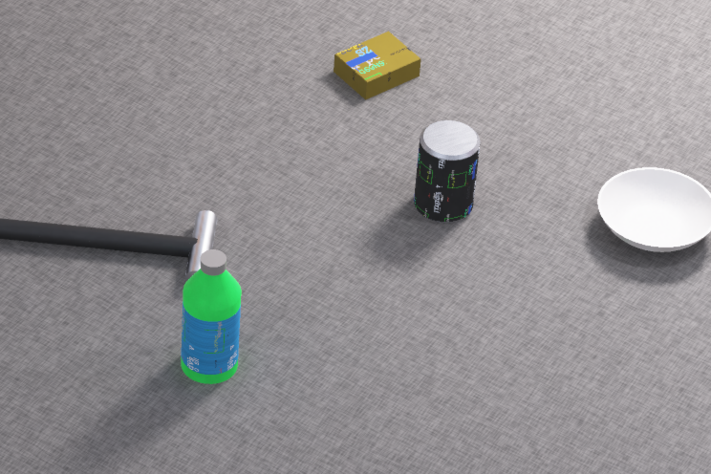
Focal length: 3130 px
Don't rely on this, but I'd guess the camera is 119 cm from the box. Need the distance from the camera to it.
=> I'd estimate 405 cm.
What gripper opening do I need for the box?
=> Around 10 cm across.
